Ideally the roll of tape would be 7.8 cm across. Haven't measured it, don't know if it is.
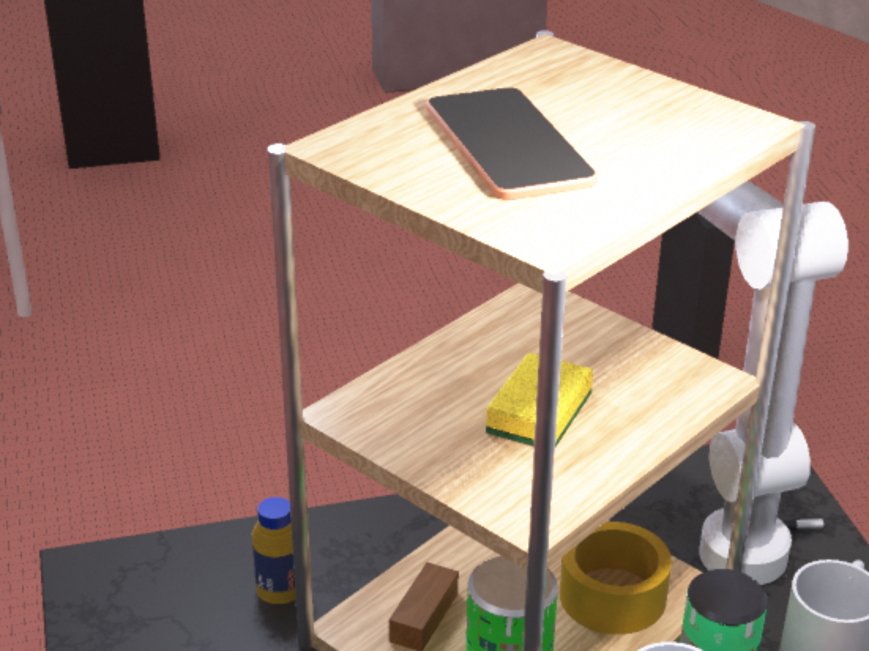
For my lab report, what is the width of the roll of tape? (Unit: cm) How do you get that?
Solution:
Depth ≈ 132.9 cm
Edges: (562, 571), (668, 584)
Span in the image = √((668 - 562)² + (584 - 571)²) = 107 px
Focal length ≈ 1500 px
True span = depth × span in the image / focal length = 132.9 × 107 / 1500 = 9.5 cm
